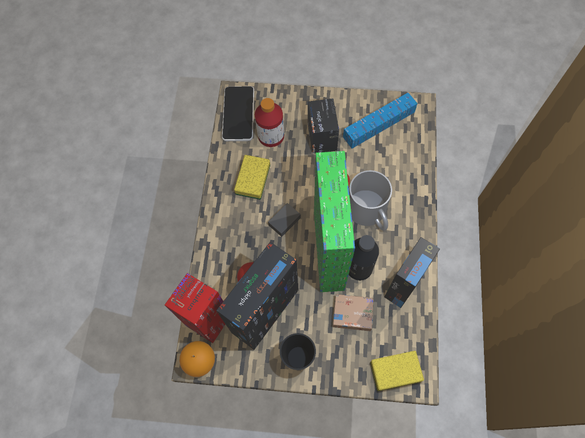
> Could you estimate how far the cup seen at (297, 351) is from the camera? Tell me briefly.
Maybe 45.4 inches.
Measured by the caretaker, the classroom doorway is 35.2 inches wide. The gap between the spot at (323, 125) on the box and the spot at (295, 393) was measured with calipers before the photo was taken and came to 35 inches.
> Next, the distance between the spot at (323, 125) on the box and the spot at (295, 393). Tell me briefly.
The answer is 35 inches.
